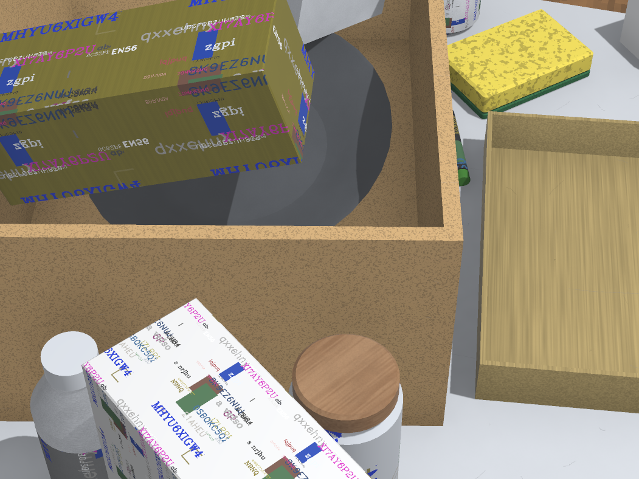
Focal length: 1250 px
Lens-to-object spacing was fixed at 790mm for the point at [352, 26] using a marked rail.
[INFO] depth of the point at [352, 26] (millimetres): 790
